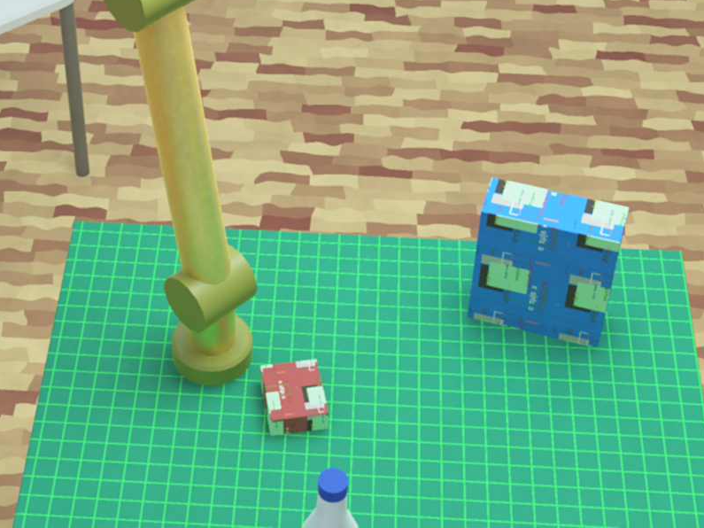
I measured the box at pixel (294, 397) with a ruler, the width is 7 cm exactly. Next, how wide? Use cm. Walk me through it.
True size ~ 7.0 cm (given)
There's nothing to calculate: the width is 7.0 cm.
